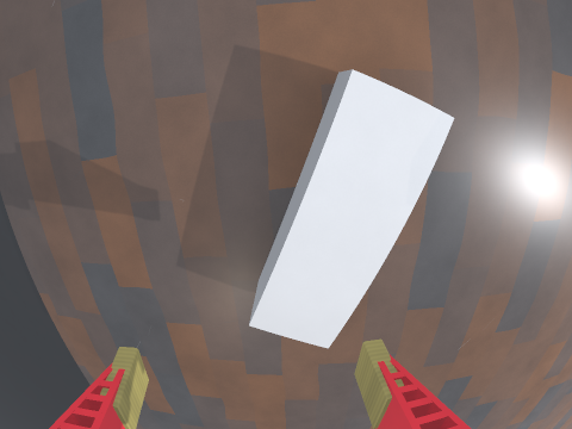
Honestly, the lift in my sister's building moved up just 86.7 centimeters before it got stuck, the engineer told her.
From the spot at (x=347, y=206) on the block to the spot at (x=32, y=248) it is 27.9 centimeters.
